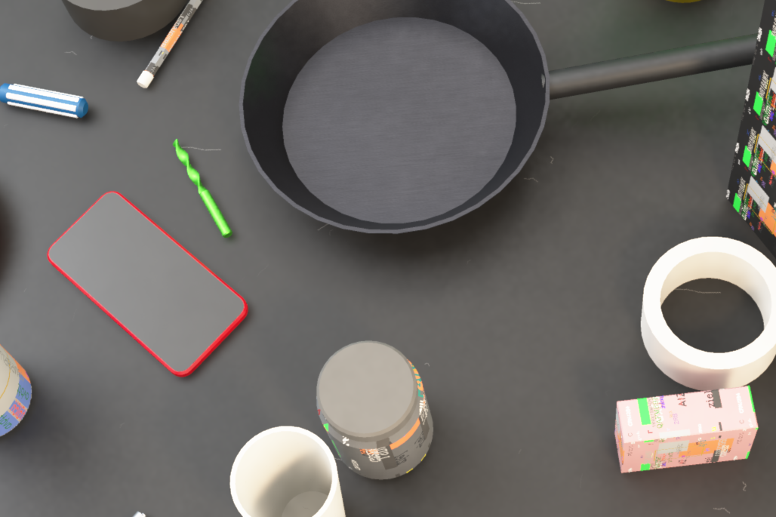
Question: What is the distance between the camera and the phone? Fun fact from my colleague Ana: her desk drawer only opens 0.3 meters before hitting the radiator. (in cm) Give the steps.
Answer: Actual size: about 7.7 cm
Opposite edges: (113, 320), (180, 245)
Size in the image = sqrt((180 - 113)^2 + (320 - 245)^2) = 101 px
Focal length: about 1520 px
Depth = focal length * actual size / size in the image = 1520 * 7.7 / 101 = 115.9 cm
